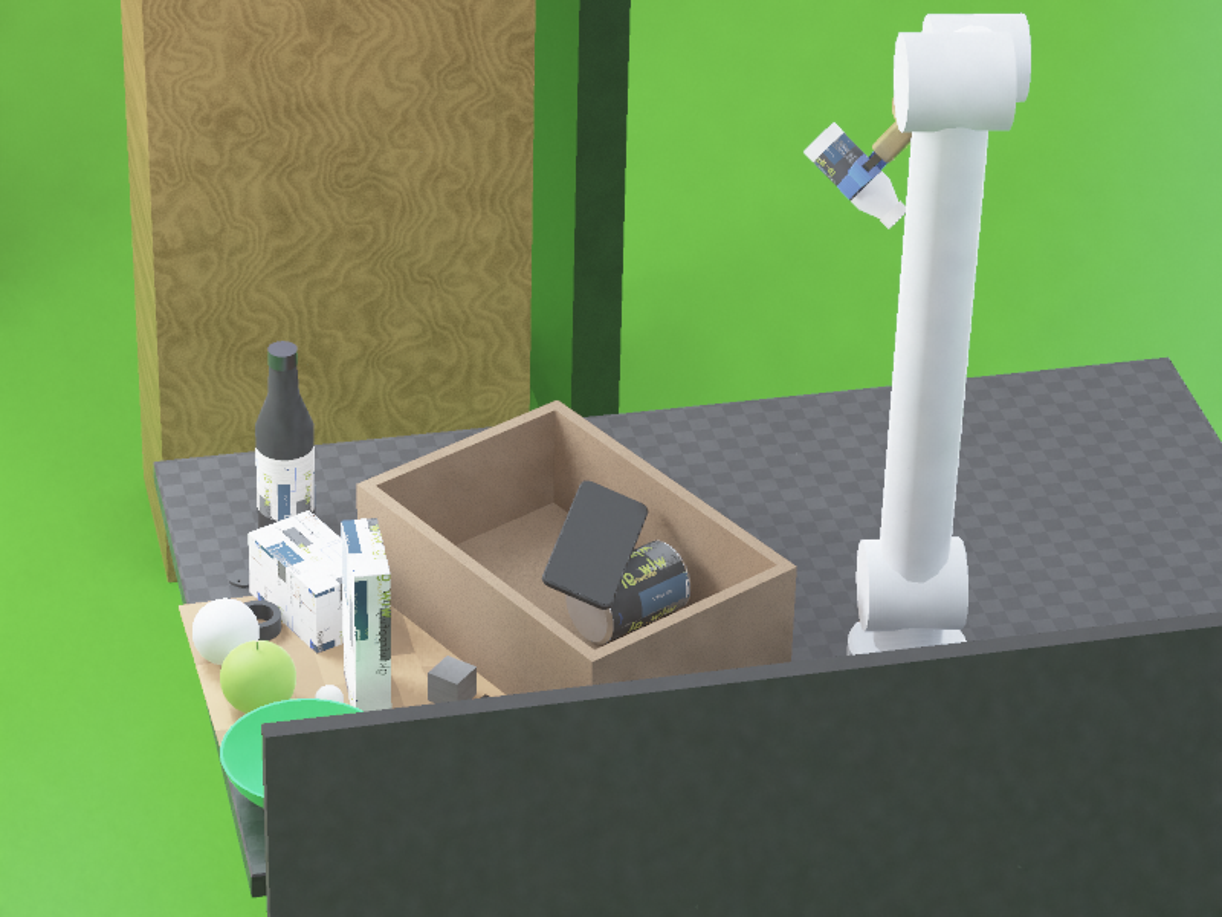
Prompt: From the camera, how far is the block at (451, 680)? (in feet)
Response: 13.3ft.

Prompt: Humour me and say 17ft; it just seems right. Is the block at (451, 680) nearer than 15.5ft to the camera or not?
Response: Yep.

